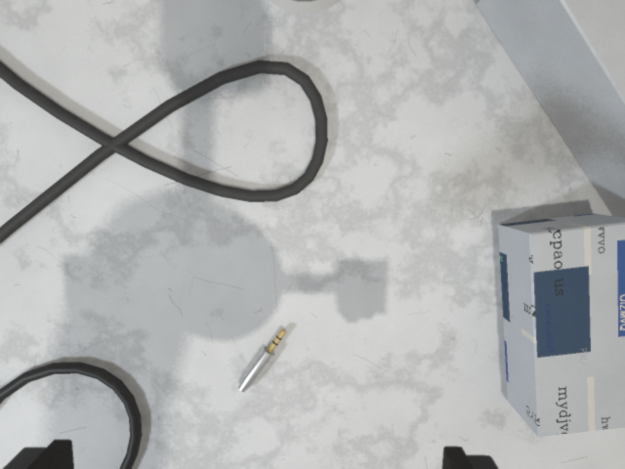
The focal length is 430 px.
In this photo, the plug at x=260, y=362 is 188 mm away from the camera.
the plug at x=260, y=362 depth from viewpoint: 188 mm.
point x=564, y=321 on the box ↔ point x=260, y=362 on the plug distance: 123 mm.
